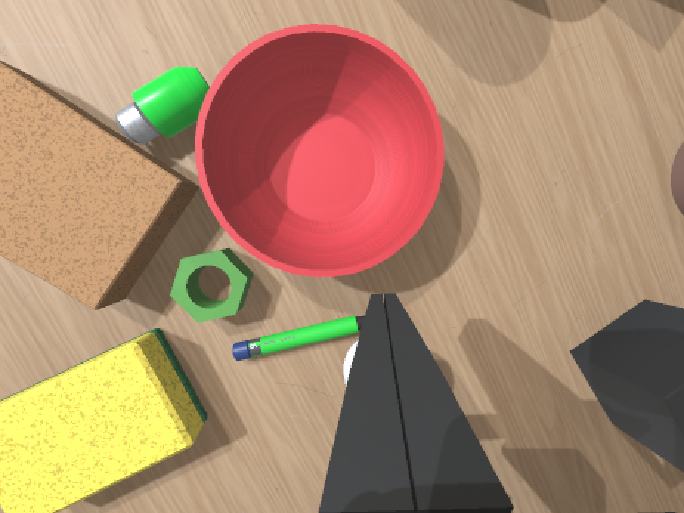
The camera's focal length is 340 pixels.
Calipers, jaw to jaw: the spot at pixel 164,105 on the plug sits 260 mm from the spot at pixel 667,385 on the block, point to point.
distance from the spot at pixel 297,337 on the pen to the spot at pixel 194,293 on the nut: 57 mm.
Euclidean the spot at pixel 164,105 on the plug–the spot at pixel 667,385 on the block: 260 mm.
